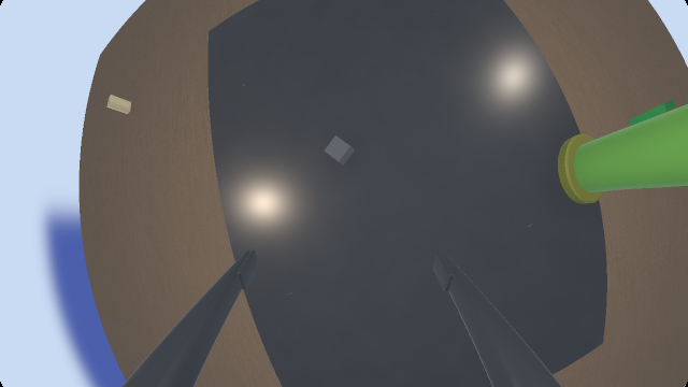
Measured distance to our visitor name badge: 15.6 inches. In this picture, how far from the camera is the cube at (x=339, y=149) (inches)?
10.6 inches

